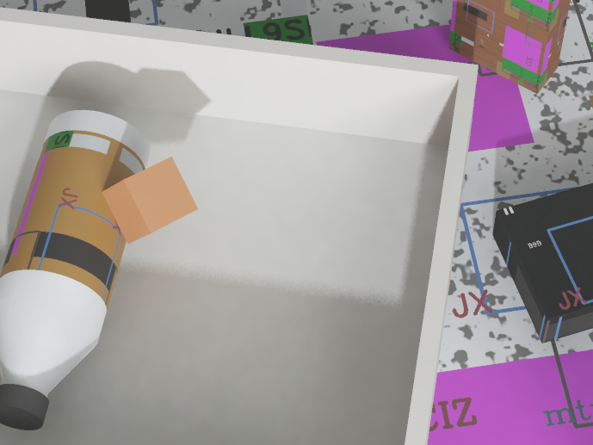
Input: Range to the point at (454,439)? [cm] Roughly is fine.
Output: Around 82 centimetres.
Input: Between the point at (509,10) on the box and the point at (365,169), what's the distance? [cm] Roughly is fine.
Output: Around 13 centimetres.
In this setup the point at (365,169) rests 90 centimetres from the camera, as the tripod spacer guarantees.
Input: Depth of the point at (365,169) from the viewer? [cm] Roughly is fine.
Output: 90 centimetres.
